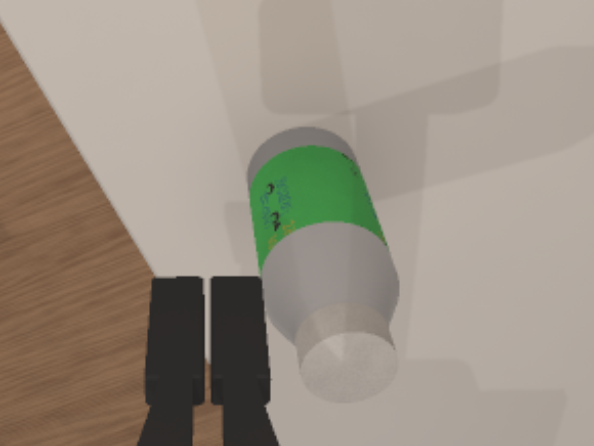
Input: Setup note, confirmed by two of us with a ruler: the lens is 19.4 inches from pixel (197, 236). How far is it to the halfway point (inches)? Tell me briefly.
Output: That comes to 9.7 inches.
